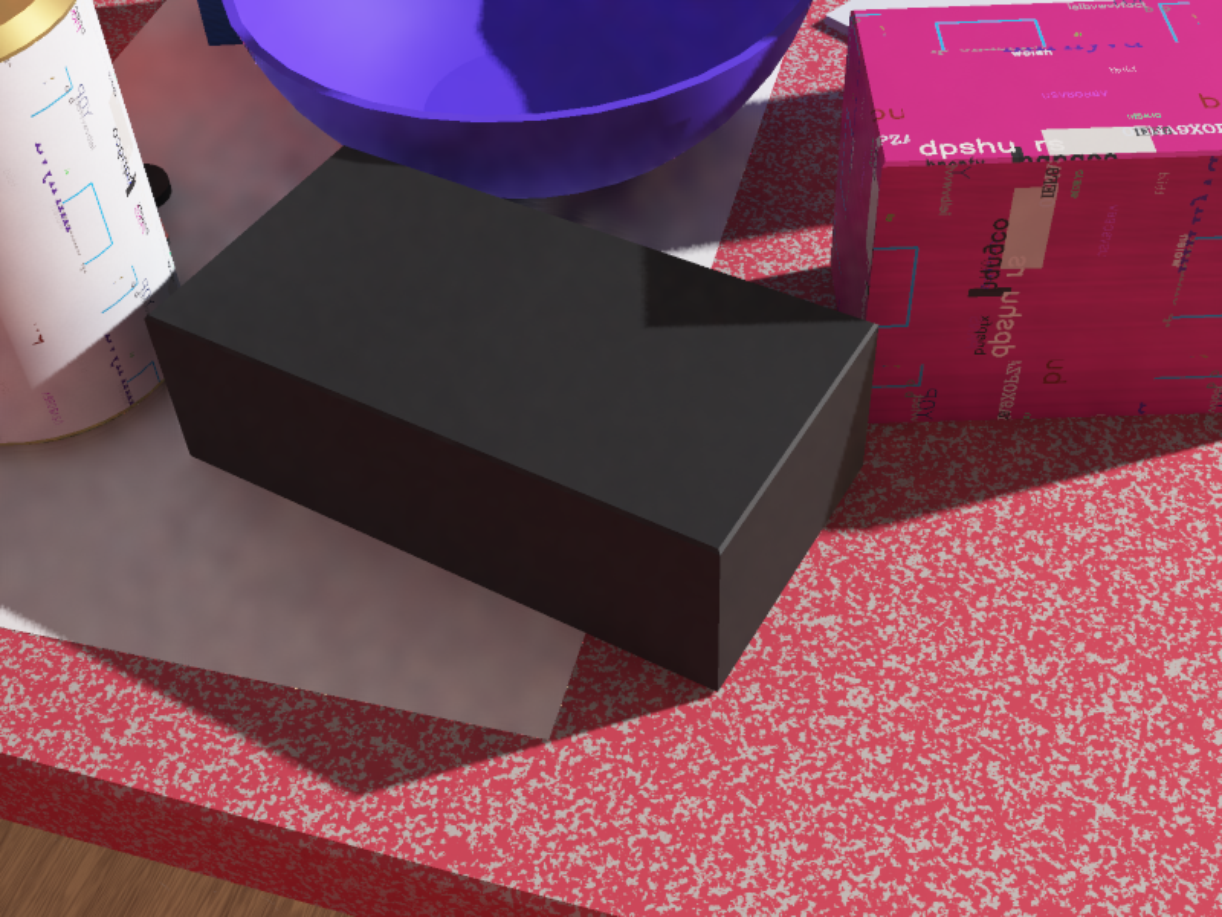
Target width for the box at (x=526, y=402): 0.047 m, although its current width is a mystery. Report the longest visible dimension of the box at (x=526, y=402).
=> Approx. 0.155 m.
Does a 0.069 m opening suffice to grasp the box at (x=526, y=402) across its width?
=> No.
